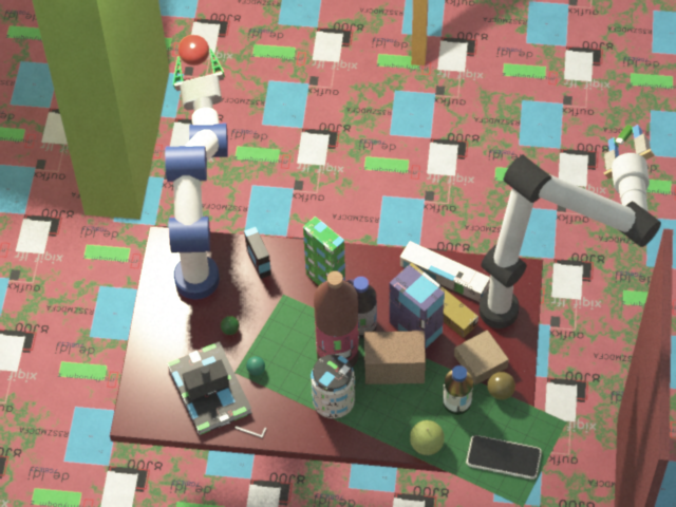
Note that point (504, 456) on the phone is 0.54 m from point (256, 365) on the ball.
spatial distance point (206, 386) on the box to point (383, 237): 1.21 m.
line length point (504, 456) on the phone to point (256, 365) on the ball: 0.54 m.
